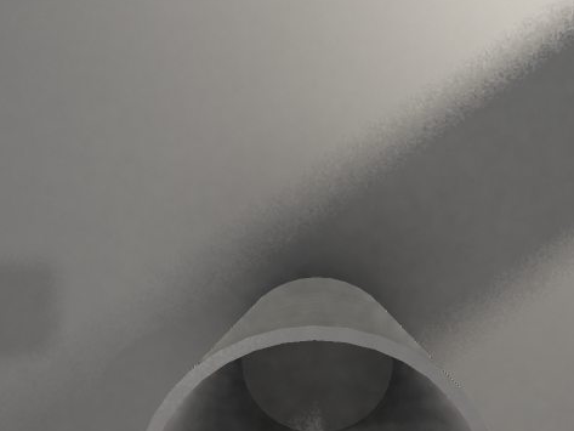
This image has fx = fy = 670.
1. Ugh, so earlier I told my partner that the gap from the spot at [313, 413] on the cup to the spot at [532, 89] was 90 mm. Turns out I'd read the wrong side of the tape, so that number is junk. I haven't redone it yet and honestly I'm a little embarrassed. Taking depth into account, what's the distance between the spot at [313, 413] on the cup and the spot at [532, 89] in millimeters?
It comes to 119 mm.
